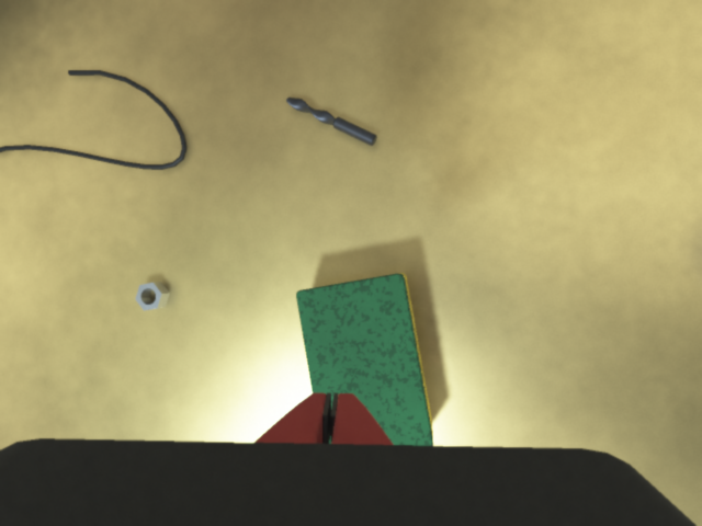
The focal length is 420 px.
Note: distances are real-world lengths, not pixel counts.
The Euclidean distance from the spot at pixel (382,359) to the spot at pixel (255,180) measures 15.9 cm.
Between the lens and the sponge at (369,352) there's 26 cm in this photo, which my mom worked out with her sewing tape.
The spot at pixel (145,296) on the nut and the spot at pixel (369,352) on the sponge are 18.2 cm apart.
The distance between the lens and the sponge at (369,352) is 26 cm.
